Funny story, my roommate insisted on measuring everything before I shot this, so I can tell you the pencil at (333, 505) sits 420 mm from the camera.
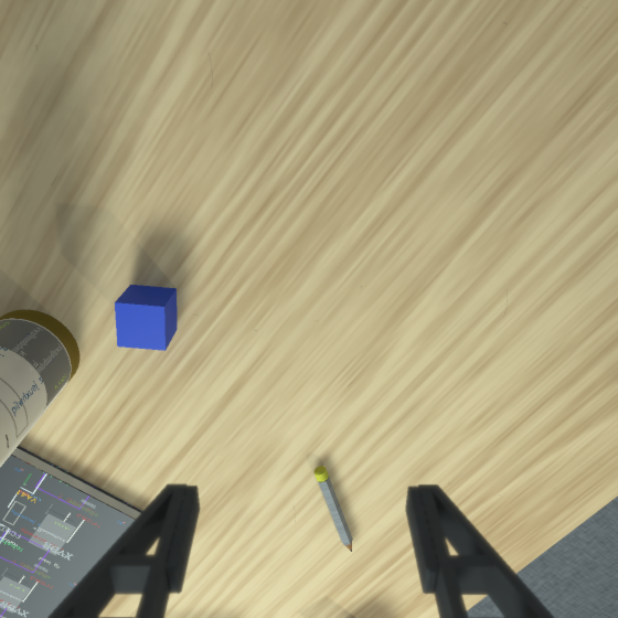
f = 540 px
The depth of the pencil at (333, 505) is 420 mm.
